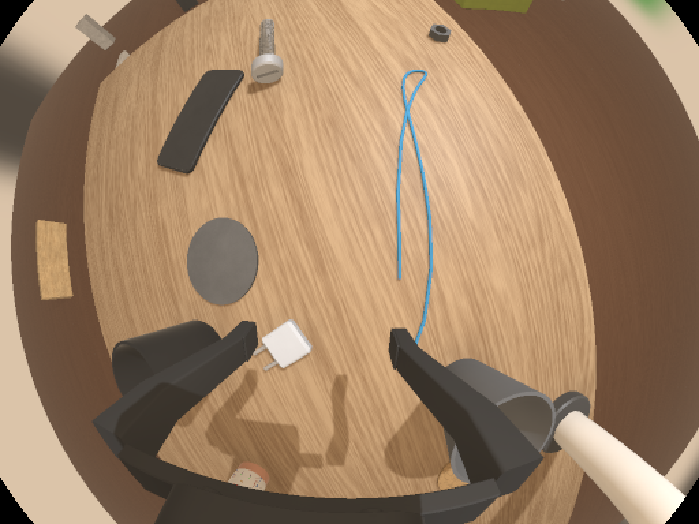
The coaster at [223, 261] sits 241mm from the camera.
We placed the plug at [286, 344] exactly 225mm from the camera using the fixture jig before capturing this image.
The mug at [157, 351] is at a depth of 157mm.
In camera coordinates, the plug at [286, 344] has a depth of 225mm.
